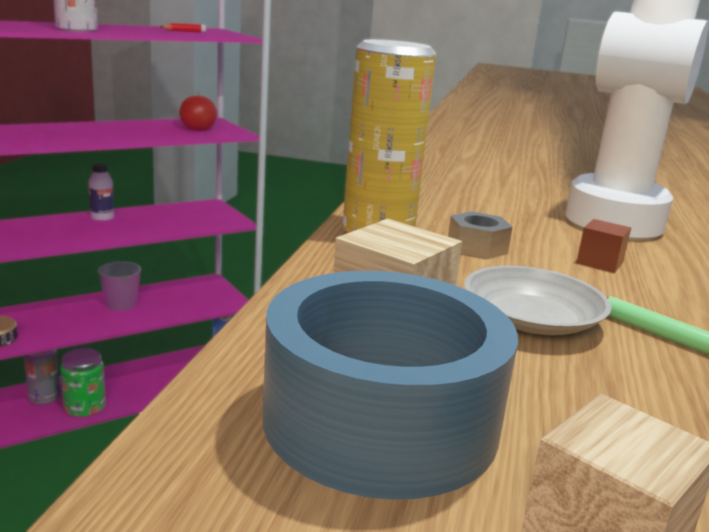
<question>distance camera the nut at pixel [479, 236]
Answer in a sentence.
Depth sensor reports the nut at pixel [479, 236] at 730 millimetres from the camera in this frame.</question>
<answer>I'll go with the given 730 millimetres.</answer>
